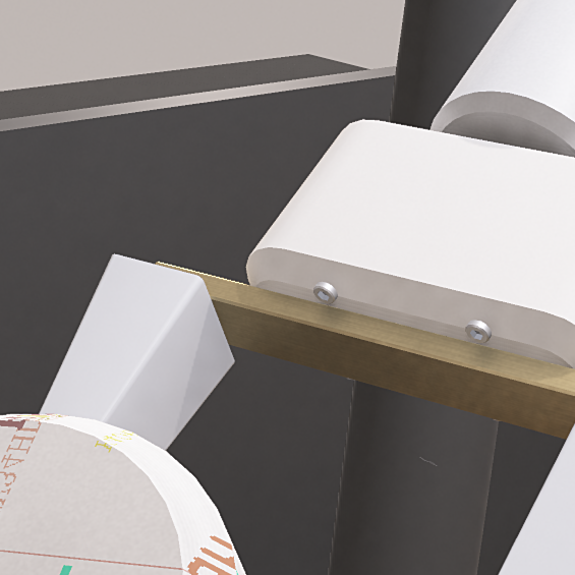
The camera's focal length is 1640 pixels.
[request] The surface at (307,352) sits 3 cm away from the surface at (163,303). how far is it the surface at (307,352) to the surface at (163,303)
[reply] 3 cm
